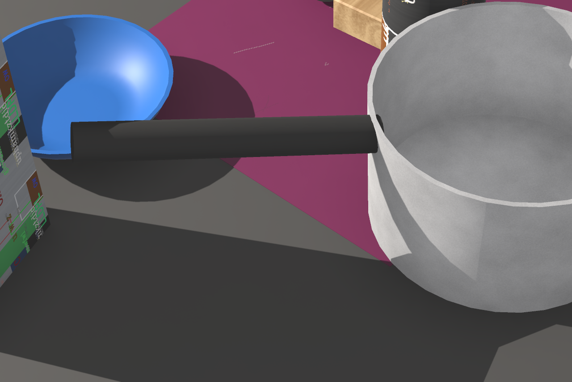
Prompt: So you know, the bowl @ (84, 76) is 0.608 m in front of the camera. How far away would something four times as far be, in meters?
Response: 2.432

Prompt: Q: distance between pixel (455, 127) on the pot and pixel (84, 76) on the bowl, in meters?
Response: 0.187

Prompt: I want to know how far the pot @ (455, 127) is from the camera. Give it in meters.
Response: 0.576

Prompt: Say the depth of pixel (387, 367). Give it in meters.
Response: 0.489

